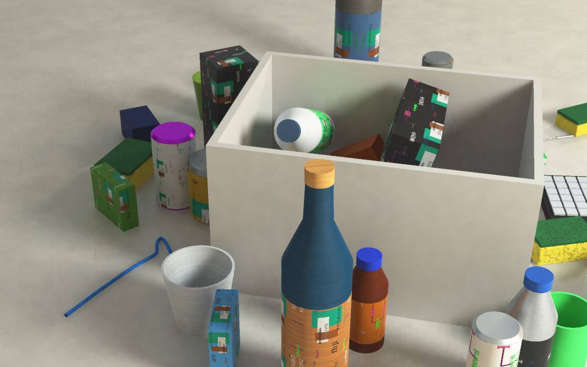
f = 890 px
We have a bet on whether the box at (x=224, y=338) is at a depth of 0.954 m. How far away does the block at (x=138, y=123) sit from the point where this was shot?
1.505 m
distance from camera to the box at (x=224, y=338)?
1 m
